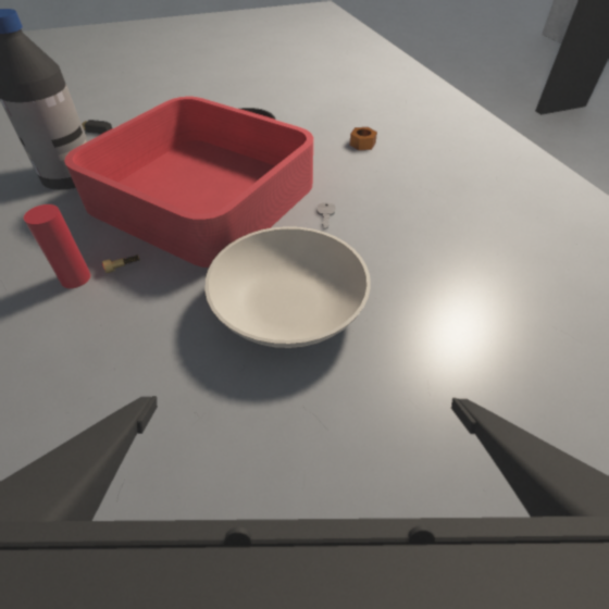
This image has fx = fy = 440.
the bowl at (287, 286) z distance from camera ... 0.41 m
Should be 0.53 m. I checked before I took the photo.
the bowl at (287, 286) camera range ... 0.53 m
